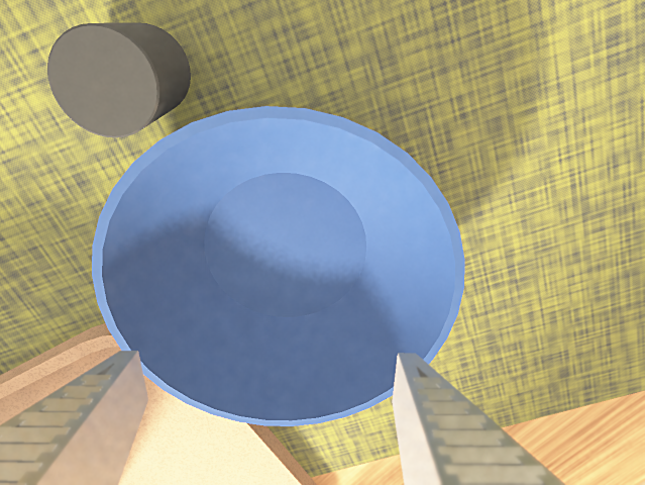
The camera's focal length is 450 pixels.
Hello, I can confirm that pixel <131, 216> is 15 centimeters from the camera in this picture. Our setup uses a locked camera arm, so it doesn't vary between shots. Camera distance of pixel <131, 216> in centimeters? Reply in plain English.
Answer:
From what you told me, 15 centimeters.
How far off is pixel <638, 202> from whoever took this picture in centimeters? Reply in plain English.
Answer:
18.5 centimeters.
